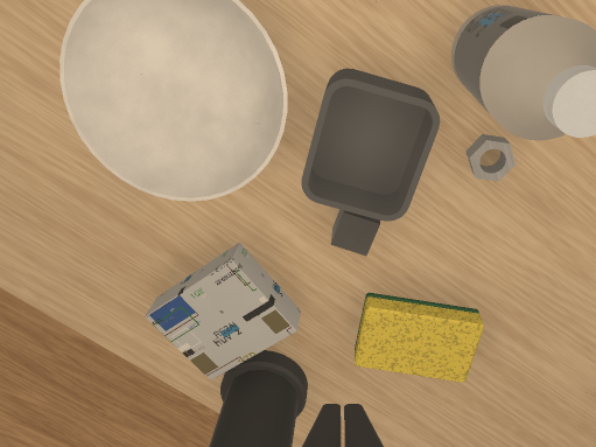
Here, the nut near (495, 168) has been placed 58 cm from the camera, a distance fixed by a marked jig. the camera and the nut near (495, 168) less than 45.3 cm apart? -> no
